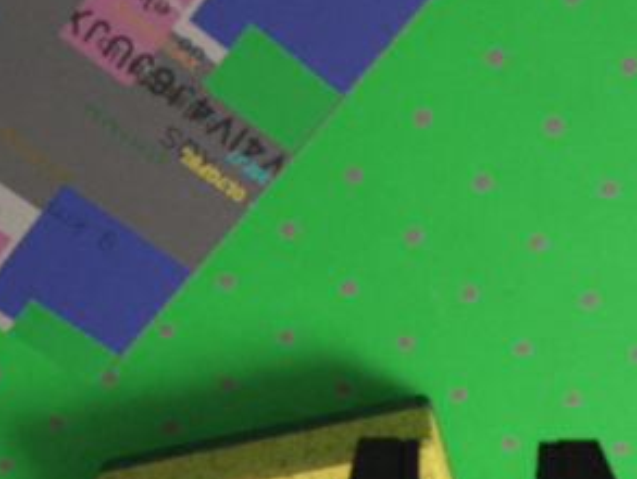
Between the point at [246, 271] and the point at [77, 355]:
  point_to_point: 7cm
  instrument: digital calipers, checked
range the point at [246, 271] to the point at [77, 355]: 7cm
